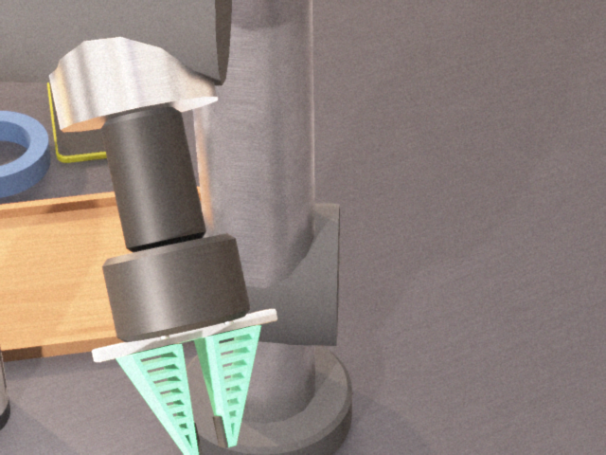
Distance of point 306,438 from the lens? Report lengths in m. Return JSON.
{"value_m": 1.28}

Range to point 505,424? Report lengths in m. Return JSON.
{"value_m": 1.34}

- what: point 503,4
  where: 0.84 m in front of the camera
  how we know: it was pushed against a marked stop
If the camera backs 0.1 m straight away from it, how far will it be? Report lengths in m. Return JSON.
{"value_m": 0.94}

